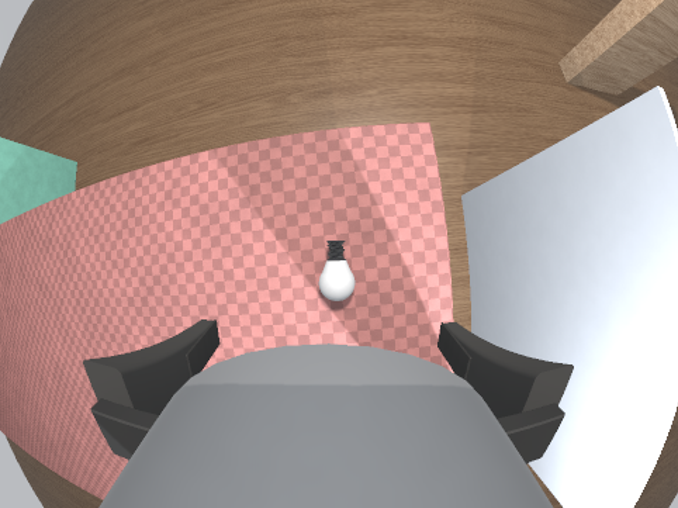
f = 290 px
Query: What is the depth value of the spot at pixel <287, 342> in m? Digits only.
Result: 0.415
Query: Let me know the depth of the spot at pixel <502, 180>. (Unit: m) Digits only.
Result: 0.789
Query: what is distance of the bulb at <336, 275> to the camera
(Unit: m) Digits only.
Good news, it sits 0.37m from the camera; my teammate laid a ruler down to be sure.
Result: 0.37
